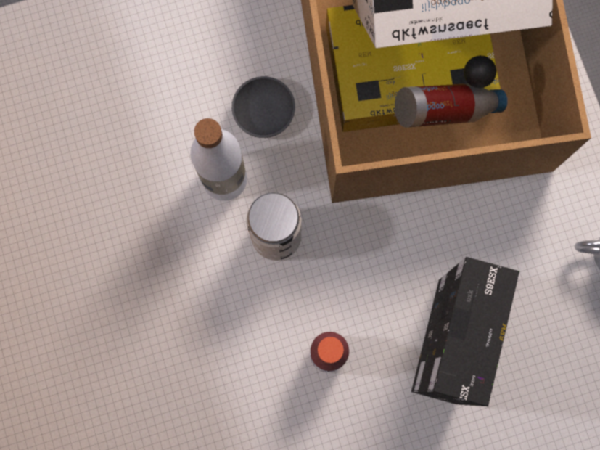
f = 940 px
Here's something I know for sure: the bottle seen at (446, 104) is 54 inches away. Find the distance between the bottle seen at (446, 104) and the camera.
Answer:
54 inches
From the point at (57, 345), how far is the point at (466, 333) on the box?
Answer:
25.6 inches
